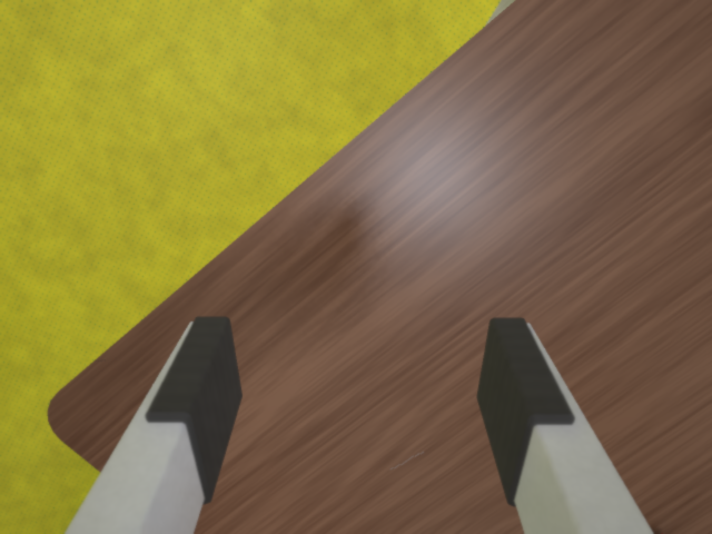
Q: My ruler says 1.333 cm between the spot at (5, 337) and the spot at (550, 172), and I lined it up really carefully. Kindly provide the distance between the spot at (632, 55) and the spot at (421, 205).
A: about 0.088 m
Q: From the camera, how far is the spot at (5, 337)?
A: about 1.125 m
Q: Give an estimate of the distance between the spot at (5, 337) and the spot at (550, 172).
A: Roughly 1.333 m. The 1.333 cm figure must have the wrong number or unit.
